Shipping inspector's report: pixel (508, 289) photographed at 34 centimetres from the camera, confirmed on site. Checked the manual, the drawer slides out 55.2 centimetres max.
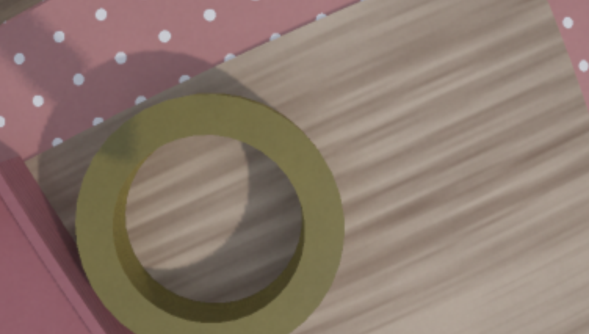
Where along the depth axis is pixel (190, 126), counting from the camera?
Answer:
Depth: 29.1 centimetres.
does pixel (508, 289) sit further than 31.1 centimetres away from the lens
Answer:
Yes.
